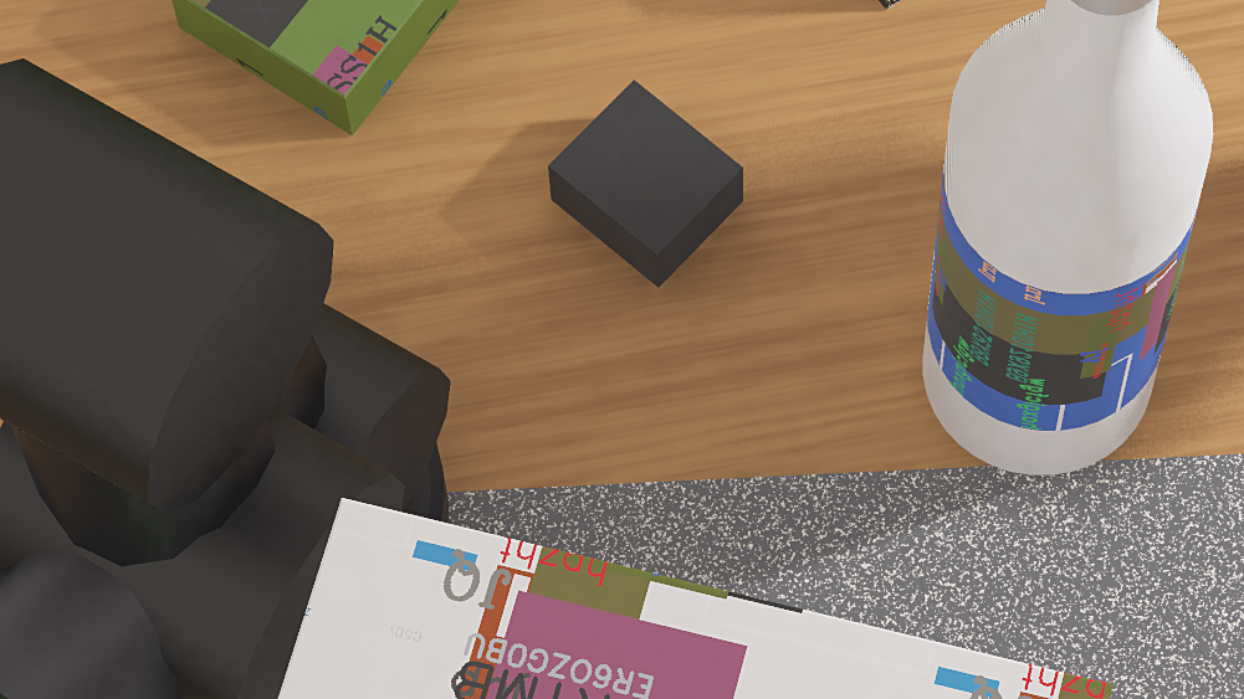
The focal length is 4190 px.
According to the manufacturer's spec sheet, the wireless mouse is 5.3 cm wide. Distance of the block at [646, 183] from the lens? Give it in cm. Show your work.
Actual size ~ 5.3 cm
Opposite edges: (583, 131), (709, 234)
Size in the image = sqrt((709 - 583)**2 + (234 - 131)**2) = 163 px
Distance from the camera = focal length * actual size / size in the image = 4190 * 5.3 / 163 = 136.2 cm
